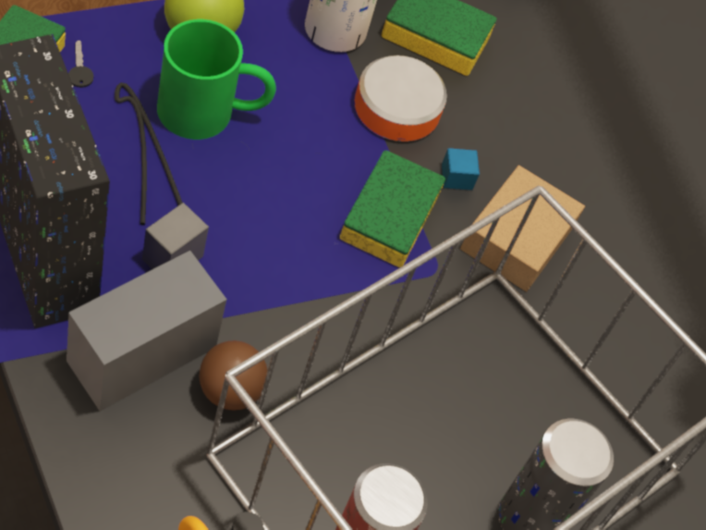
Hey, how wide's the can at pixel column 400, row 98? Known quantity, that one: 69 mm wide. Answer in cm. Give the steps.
Physical size ≈ 6.9 cm, as given
Answer: 6.9 cm
